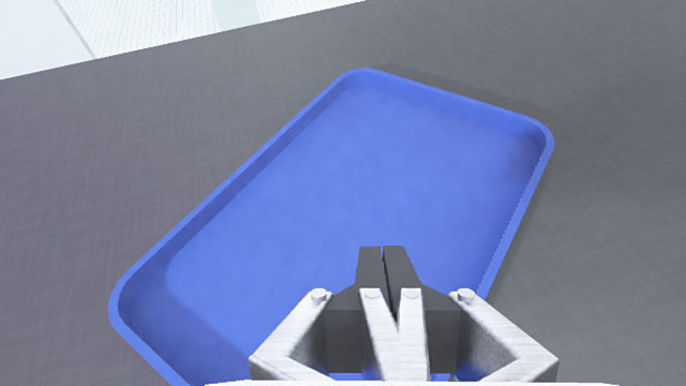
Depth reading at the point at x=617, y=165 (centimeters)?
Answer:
The depth is 25.8 cm.
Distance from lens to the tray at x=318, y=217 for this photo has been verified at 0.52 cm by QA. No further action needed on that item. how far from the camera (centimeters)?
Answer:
Roughly 24.7 cm. The 0.52 cm figure must have the wrong number or unit.
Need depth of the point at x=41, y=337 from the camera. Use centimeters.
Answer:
Roughly 21.3 cm.
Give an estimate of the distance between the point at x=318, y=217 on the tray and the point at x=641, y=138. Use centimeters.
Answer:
Somewhere around 25.2 cm.
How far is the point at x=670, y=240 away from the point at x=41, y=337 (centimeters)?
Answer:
I'd say 38.5 cm.
